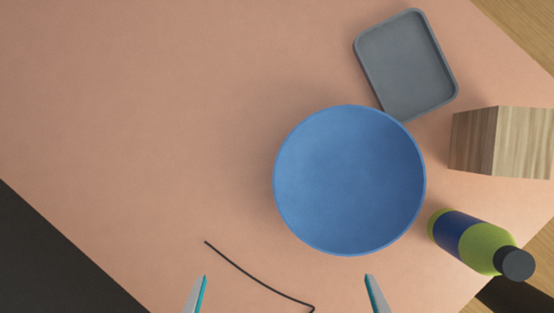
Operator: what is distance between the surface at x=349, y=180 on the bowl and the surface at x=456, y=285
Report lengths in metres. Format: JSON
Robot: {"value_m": 0.204}
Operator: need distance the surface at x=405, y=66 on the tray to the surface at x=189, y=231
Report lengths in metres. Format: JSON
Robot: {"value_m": 0.362}
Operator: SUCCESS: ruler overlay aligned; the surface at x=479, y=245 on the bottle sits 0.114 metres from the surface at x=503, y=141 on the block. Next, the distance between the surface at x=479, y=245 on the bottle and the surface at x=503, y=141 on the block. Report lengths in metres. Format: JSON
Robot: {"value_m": 0.114}
